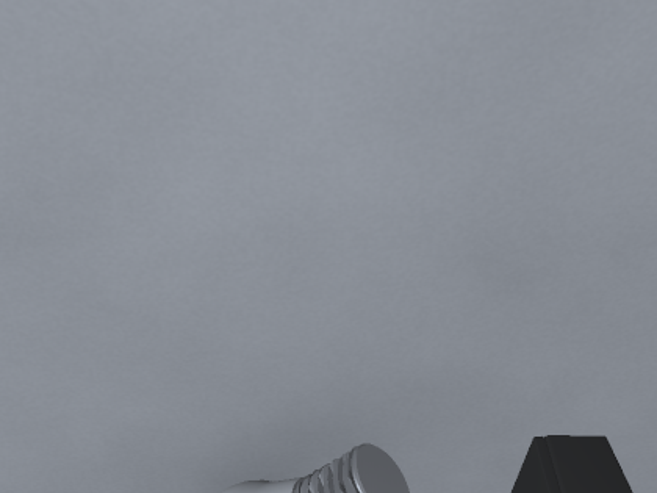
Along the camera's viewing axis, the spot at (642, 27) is 112 mm out.
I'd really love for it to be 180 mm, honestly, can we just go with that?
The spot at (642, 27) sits 112 mm from the camera.
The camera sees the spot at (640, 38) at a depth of 113 mm.
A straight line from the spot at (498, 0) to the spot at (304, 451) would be 90 mm long.
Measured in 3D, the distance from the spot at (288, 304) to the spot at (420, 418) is 38 mm.
